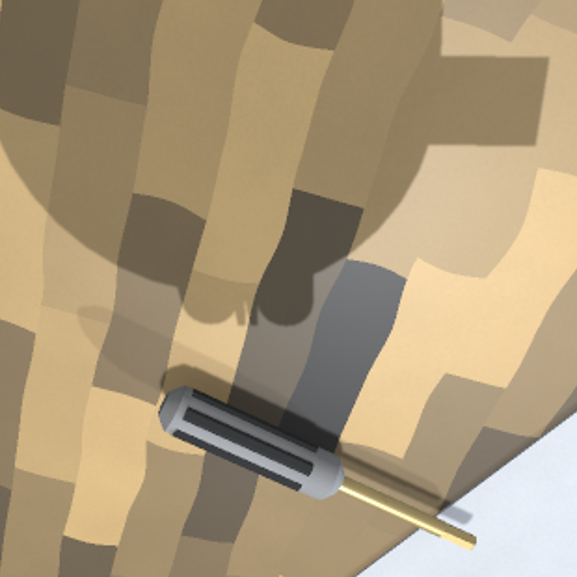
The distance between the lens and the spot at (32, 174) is 18 centimeters.
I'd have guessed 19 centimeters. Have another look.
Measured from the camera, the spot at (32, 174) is 18 centimeters away.
